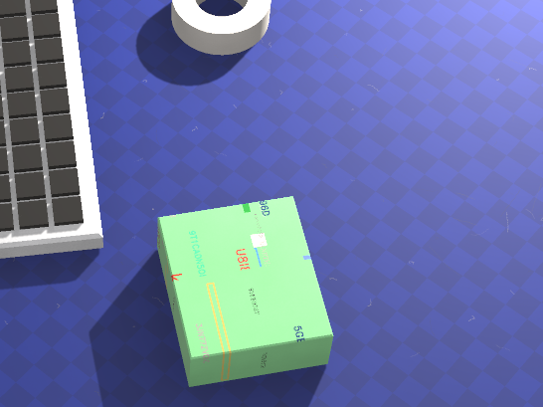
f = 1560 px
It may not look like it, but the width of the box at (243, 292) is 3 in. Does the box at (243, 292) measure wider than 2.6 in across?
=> yep
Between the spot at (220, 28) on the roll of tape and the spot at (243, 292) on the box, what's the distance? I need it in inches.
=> Straight line: 7.4 in.
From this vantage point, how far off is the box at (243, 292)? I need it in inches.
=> The depth is 31.6 in.
